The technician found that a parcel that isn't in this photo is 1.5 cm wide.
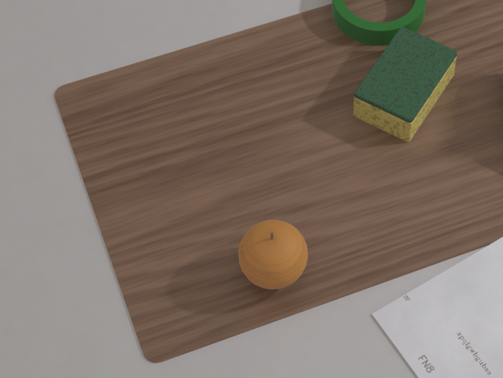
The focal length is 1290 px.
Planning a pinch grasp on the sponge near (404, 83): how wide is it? ~7 cm
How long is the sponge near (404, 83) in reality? ~10 cm
